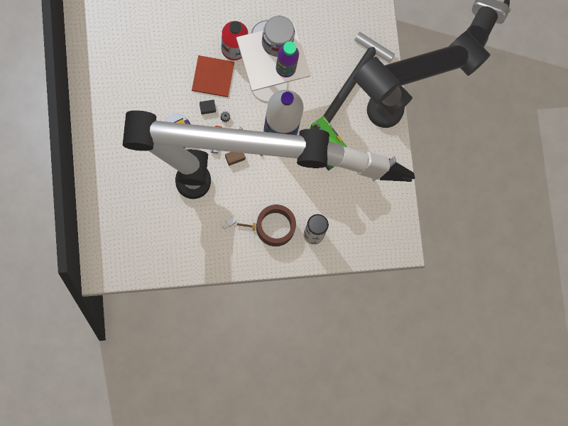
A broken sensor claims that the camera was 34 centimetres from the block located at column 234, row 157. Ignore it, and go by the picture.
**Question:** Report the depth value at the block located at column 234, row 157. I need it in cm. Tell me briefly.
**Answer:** Close to 353 centimetres.

